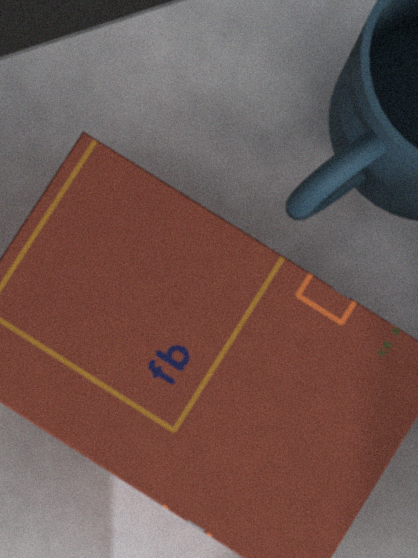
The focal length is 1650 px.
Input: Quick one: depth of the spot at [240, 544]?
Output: ~585 millimeters
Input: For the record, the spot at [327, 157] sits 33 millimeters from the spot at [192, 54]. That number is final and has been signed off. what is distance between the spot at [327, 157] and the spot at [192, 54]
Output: 33 millimeters
